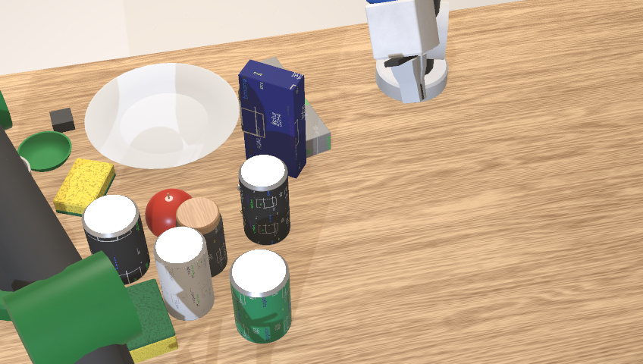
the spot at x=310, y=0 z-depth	2838 mm
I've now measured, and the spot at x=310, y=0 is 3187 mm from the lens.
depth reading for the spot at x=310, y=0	3187 mm
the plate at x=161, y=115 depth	1678 mm
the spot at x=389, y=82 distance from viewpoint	1687 mm
